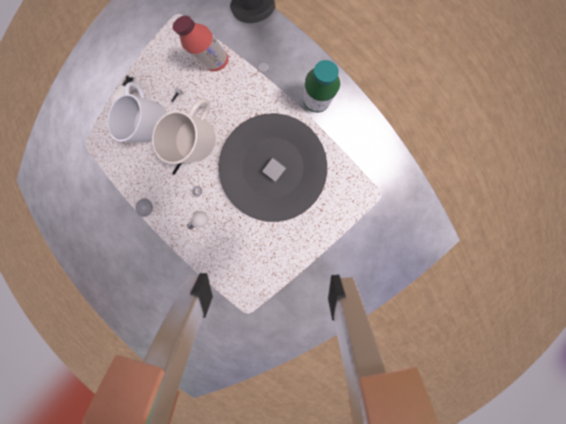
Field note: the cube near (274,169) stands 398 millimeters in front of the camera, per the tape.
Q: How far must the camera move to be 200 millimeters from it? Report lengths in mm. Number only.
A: 198
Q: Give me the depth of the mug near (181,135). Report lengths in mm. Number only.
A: 422
